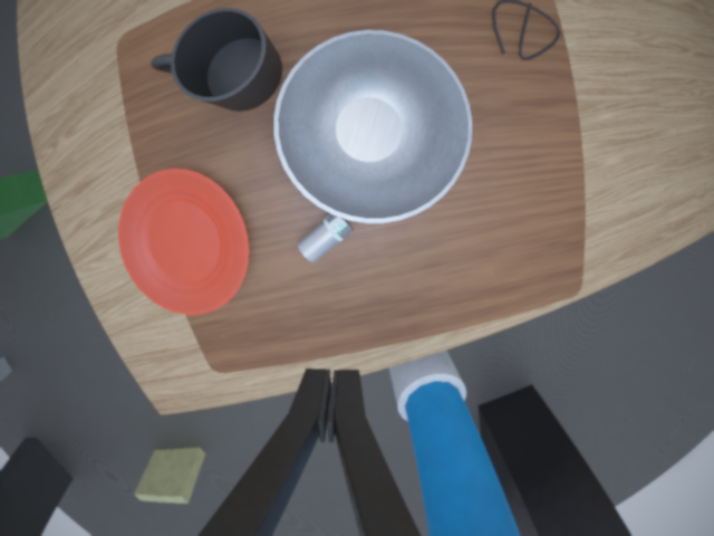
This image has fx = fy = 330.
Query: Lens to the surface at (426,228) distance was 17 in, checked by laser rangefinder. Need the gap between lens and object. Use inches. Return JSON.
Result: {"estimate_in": 17}
